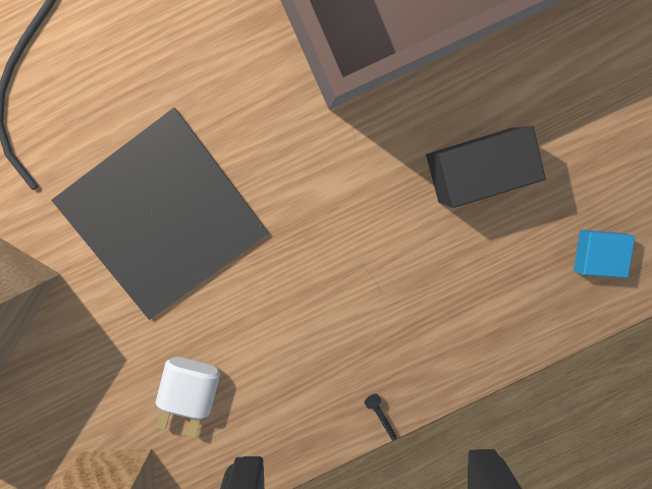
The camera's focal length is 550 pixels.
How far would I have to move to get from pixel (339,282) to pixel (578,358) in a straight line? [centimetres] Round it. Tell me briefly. About 106 cm, straight-line.
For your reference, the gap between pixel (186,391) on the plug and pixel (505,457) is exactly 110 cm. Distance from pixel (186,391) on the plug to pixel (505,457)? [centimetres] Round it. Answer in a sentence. No need to estimate: it's 110 cm.
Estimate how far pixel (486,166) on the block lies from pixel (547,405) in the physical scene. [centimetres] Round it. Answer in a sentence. It comes to 108 cm.
